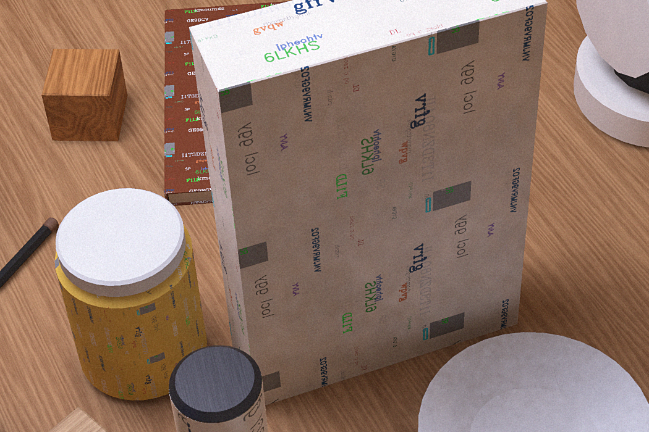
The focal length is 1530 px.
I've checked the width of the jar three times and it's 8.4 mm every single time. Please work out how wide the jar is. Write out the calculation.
8.4 mm can't be right, so I'll go by the picture.
Distance ≈ 96.6 cm
Opposite edges: (65, 305), (197, 283)
Size in the image = √((197 - 65)² + (305 - 283)²) = 134 px
Real size = distance × size in the image / focal length = 96.6 × 134 / 1530 = 8.5 cm
